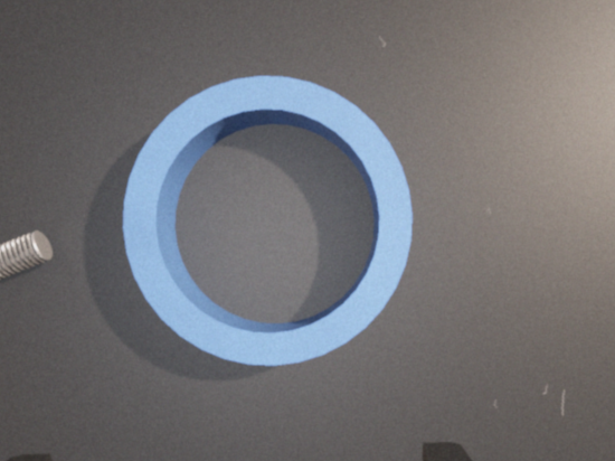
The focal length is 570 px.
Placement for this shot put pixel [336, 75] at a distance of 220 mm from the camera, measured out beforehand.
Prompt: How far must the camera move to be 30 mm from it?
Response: 190 mm.

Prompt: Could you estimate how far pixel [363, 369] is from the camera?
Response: Approx. 216 mm.

